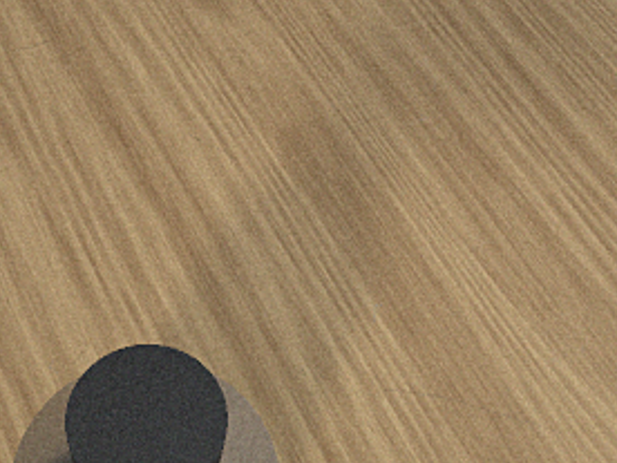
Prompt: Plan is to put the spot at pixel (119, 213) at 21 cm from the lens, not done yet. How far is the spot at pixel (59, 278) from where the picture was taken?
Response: 30.6 cm

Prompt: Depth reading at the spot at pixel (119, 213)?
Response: 32.6 cm

